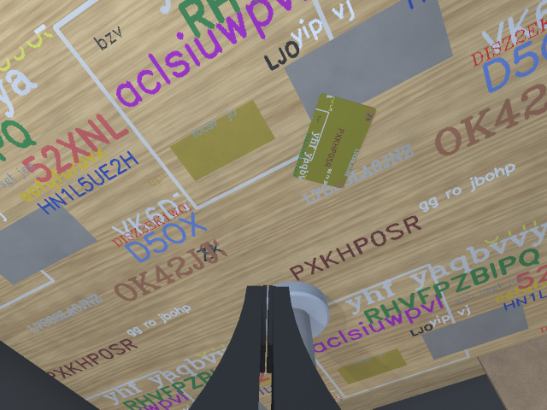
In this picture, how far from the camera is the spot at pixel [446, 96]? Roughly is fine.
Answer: 0.34 m.
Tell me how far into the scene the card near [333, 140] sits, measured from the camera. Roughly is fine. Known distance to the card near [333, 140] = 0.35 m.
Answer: 0.35 m.
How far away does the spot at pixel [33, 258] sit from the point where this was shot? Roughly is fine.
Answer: 0.42 m.
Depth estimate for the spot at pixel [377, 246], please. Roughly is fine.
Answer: 0.42 m.
